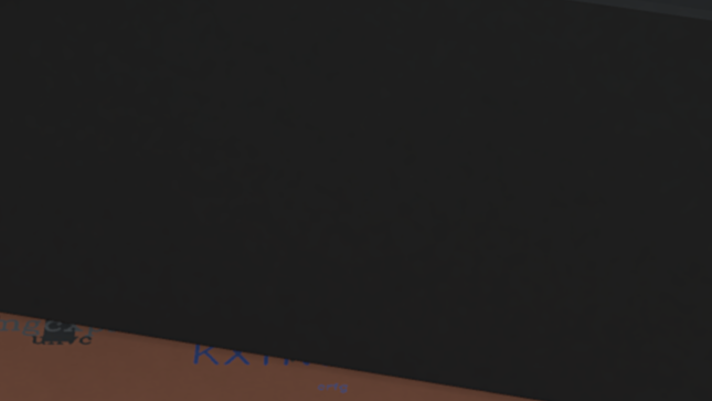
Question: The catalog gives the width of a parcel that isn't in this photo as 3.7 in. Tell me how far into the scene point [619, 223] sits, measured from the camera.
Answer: 23.1 in

